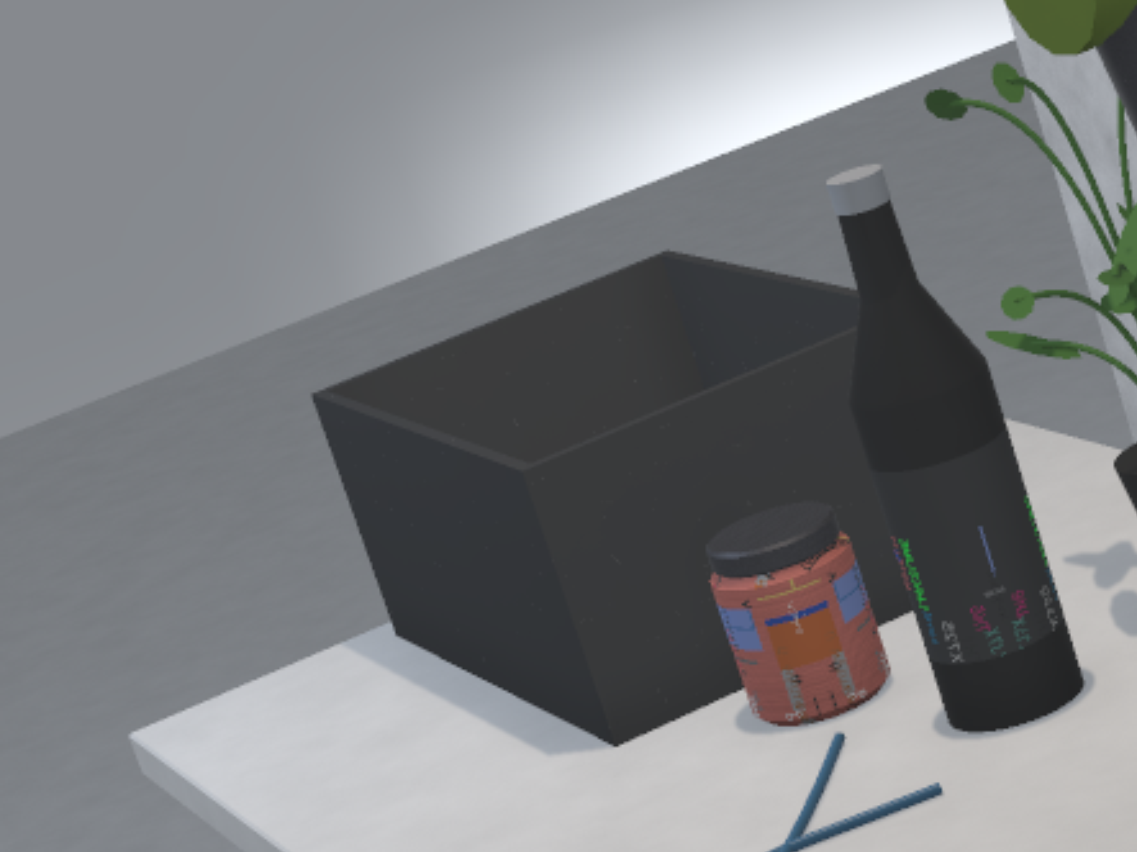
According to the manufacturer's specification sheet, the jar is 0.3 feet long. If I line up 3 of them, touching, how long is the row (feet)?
0.9 feet.

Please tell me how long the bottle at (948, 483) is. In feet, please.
Approximately 0.8 feet.

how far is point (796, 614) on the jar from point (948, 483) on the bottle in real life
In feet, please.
Approximately 0.4 feet.

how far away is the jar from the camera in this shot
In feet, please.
Approximately 5.3 feet.

